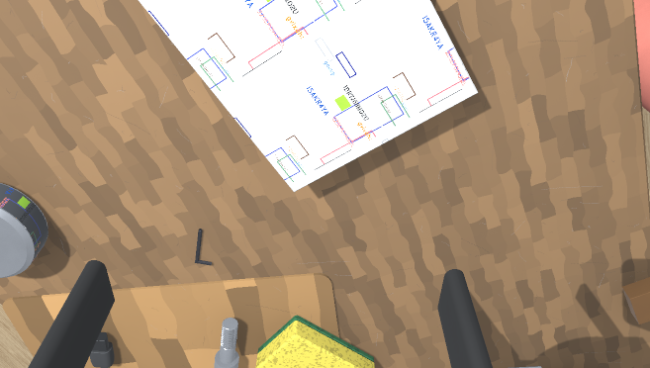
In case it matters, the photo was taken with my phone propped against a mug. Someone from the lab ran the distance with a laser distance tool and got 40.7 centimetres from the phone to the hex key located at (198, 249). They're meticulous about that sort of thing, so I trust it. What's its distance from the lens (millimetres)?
407 millimeters
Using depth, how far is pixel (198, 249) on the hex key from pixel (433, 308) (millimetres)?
202 millimeters
